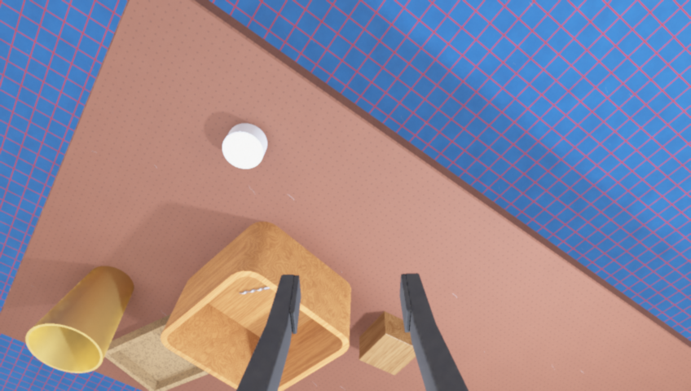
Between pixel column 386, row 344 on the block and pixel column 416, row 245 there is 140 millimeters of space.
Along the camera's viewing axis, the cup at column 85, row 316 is 478 millimeters out.
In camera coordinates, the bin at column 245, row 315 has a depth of 587 millimeters.
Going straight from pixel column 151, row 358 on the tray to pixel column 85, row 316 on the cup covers 198 millimeters.
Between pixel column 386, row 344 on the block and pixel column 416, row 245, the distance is 140 millimeters.
